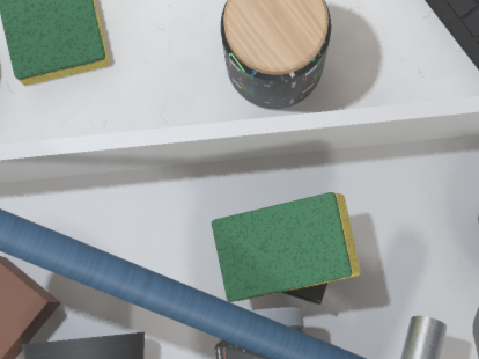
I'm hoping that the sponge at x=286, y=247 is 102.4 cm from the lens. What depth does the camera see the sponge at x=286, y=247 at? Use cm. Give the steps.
True size ~ 9.5 cm
Opposite edges: (219, 260), (350, 232)
Size in the image = sqrt((350 - 219)**2 + (260 - 232)**2) = 134 px
Focal length ~ 1230 px
Depth = focal length * true size / size in the image = 1230 * 9.5 / 134 = 87.2 cm
